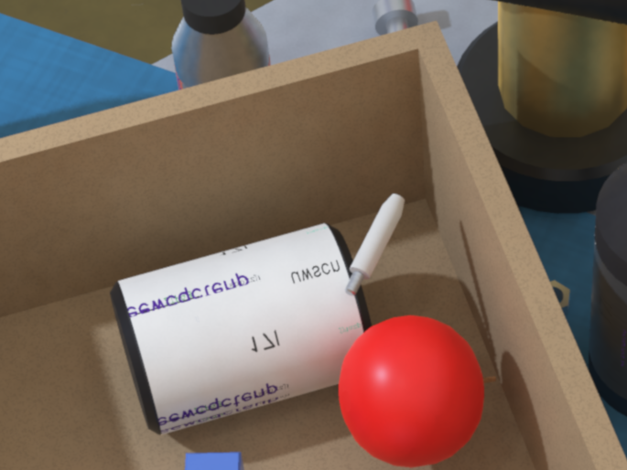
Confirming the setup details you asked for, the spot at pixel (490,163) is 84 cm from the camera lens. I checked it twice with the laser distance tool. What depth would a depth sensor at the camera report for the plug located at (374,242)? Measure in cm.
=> That's 86 cm.
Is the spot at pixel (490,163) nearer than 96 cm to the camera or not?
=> yes
